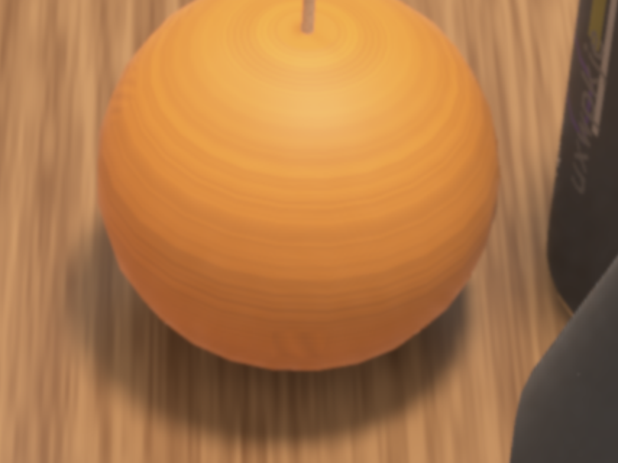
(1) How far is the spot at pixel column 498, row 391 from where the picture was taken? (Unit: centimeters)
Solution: 65.6
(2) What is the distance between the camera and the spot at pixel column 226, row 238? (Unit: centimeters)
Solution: 61
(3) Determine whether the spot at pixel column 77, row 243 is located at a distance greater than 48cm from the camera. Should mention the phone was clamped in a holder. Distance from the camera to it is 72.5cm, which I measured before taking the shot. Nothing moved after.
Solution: Yes
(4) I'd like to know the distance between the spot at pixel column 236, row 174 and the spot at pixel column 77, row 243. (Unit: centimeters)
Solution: 8.8
